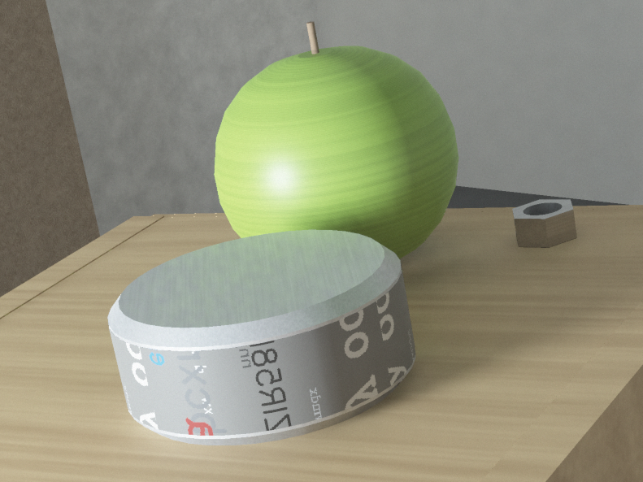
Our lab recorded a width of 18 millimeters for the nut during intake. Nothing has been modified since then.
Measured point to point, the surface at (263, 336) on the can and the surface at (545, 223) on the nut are 144 millimeters apart.
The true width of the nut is 18 millimeters.
